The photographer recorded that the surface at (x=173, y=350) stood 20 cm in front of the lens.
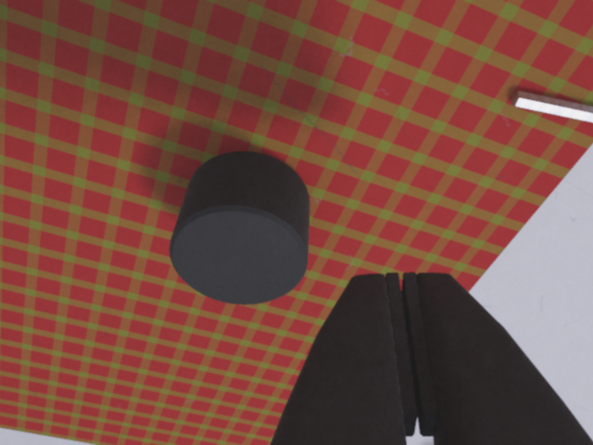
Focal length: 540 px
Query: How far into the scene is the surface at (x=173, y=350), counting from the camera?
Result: The camera is 20 cm from the surface at (x=173, y=350).
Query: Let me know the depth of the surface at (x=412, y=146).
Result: It's 14 cm away.
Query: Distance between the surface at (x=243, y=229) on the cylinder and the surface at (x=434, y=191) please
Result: Straight line: 5.6 cm.
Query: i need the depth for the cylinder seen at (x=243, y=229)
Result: 12.8 cm from the camera.
